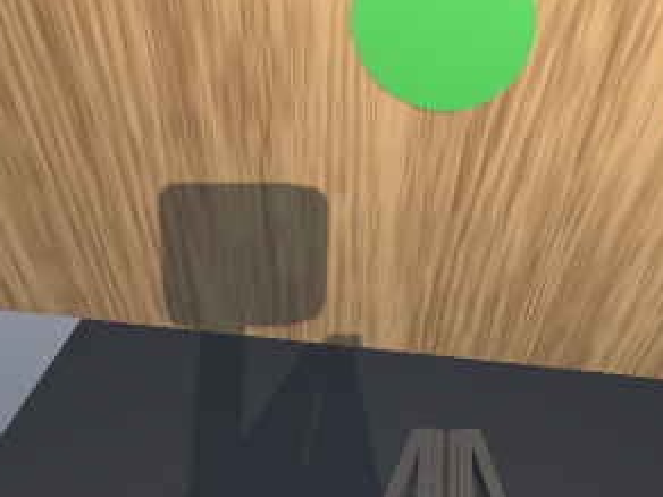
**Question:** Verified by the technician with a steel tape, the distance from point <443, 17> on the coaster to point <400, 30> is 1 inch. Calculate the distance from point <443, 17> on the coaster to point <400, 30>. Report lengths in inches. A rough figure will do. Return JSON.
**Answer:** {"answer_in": 1}

